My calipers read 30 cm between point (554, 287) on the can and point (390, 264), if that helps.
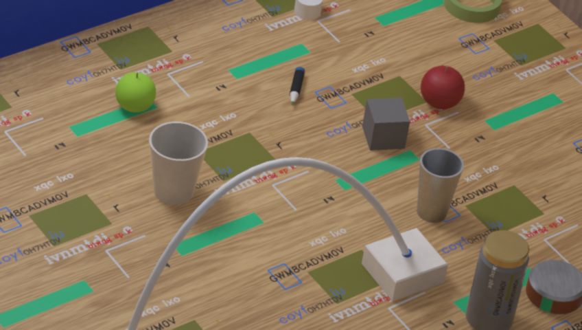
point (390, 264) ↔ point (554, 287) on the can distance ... 30 cm.
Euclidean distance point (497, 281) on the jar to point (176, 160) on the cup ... 63 cm.
